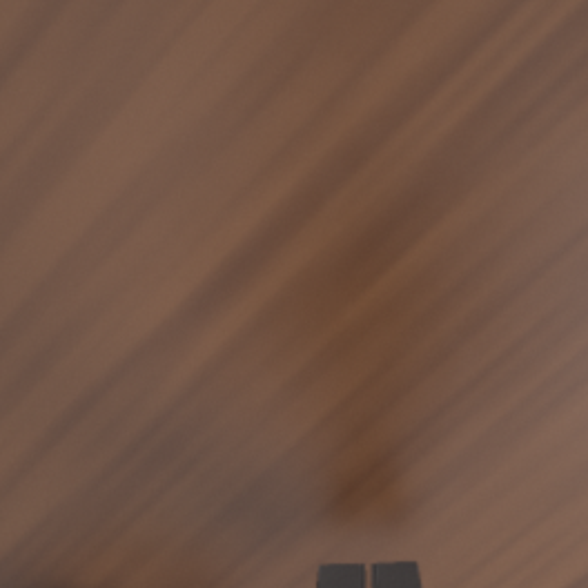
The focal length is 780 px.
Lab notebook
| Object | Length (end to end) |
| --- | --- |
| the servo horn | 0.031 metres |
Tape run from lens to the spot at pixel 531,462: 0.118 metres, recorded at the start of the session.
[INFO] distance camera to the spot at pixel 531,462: 0.118 metres
